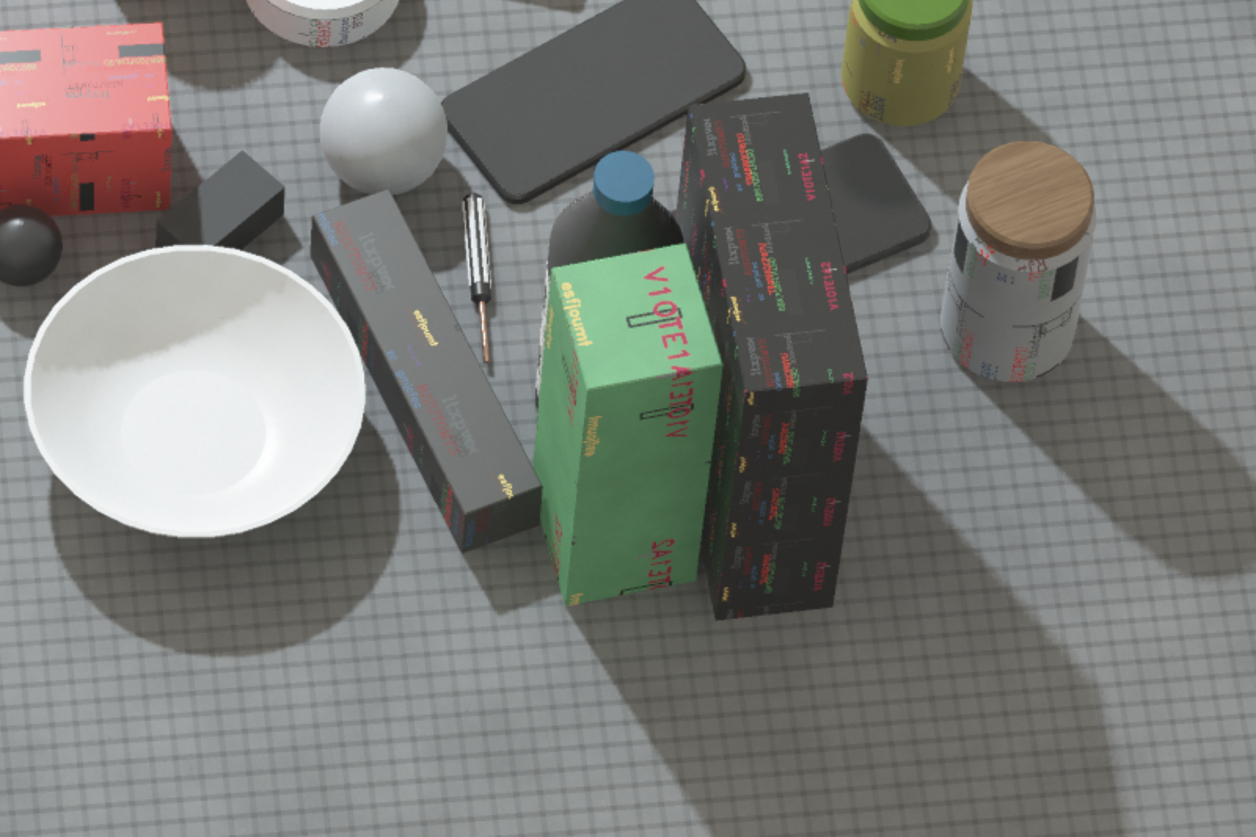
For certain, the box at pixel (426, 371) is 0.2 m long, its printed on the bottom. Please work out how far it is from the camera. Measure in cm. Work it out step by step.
Real size ≈ 20.0 cm (from the question)
Endpoints: (342, 206), (509, 535)
Size in the image = √((509 − 342)² + (535 − 206)²) = 369 px
Focal length ≈ 8910 px
Distance = focal length × real size ÷ size in the image = 8910 × 20.0 ÷ 369 = 482.9 cm
